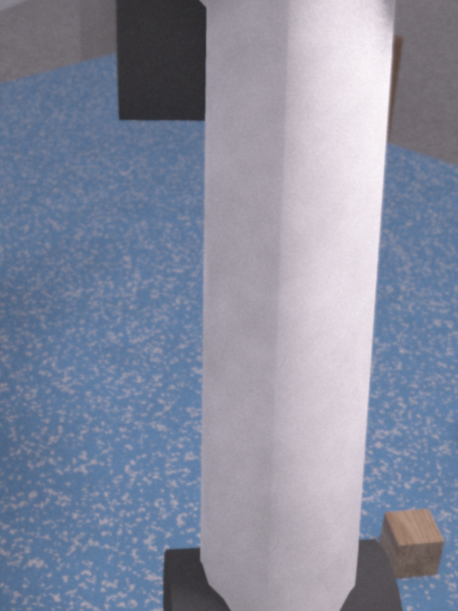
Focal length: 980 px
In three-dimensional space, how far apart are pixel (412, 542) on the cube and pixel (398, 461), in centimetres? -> 13.9
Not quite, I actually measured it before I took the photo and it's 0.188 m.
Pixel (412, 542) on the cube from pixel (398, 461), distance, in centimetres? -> 18.8
